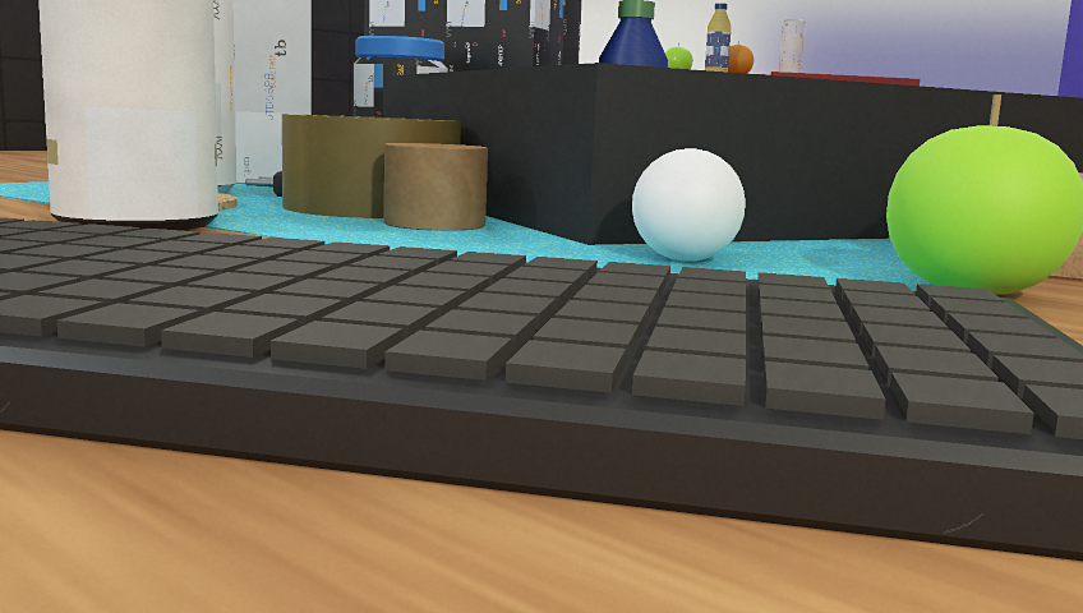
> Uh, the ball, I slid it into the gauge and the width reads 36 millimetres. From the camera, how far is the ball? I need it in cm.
30.4 centimeters
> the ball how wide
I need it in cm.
3.6 centimeters
